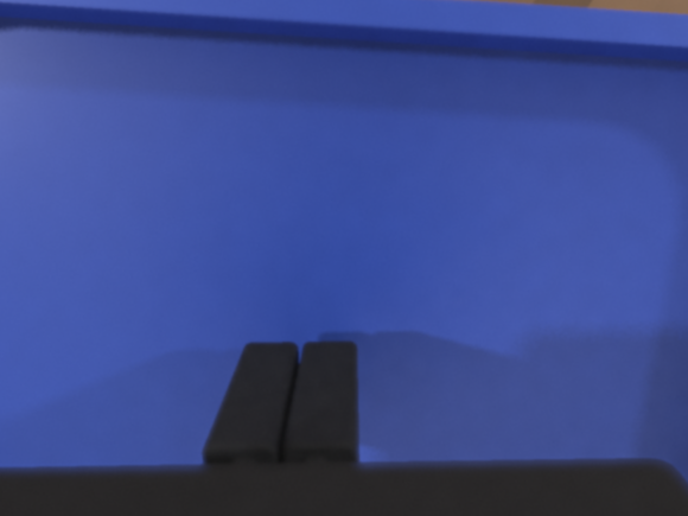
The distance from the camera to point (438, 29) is 7.8 centimetres.
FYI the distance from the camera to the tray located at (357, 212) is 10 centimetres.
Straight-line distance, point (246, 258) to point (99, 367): 3.5 centimetres.
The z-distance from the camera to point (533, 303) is 10.3 centimetres.
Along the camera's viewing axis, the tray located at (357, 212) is 10 centimetres out.
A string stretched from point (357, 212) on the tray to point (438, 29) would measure 3.4 centimetres.
